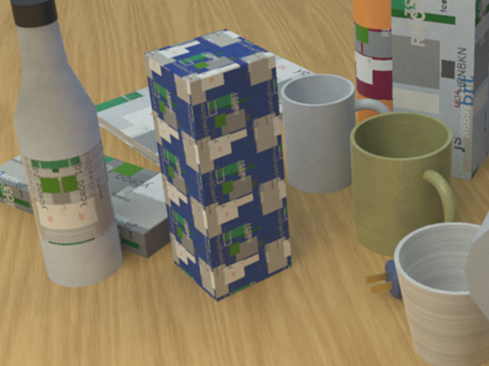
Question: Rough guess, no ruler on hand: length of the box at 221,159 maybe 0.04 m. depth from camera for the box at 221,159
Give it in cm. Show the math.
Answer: Actual size: about 19.8 cm
Edges: (206, 35), (243, 288)
Size in the image = sqrt((243 - 206)^2 + (288 - 35)^2) = 256 px
Focal length: about 990 px
Distance = focal length * actual size / size in the image = 990 * 19.8 / 256 = 76.6 cm
